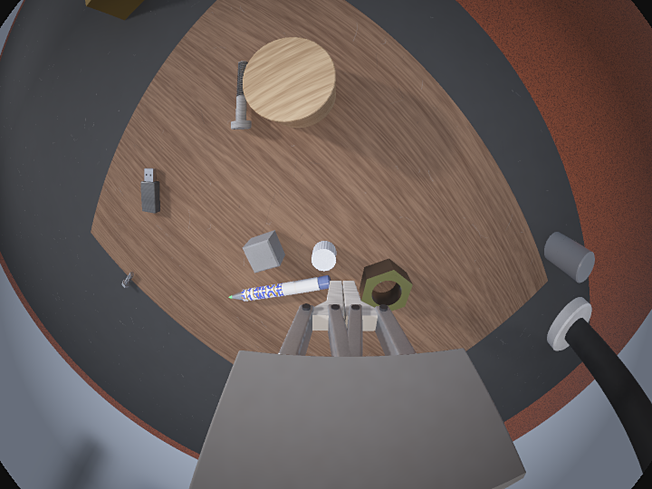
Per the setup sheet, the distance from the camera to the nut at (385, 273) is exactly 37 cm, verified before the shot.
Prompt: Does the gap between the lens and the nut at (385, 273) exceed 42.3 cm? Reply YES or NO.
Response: NO

